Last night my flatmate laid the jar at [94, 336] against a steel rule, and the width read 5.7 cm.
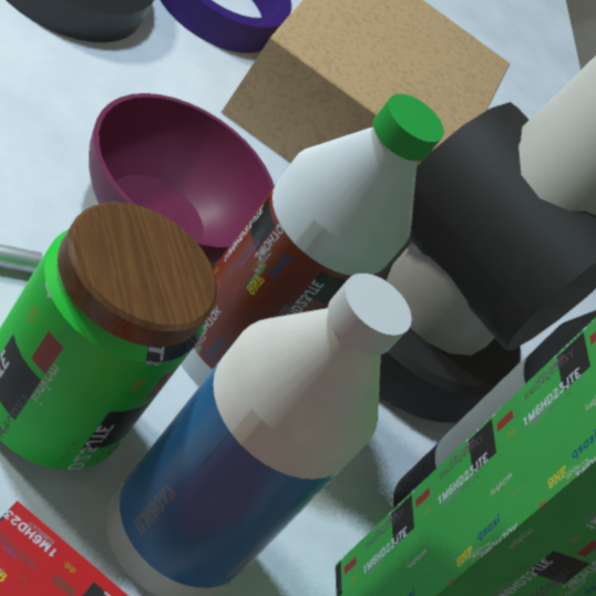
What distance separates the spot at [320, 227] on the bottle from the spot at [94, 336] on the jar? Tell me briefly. 9.8 cm
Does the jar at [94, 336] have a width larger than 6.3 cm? no
